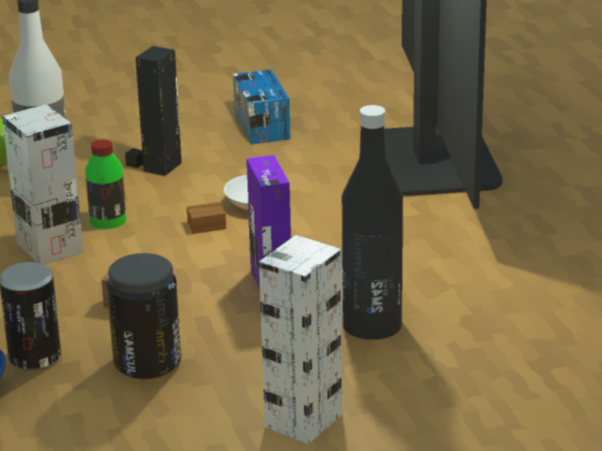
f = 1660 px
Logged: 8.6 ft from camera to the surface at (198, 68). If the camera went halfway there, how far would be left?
4.3 ft.
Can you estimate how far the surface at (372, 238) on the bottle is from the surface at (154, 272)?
Approximately 0.8 ft.
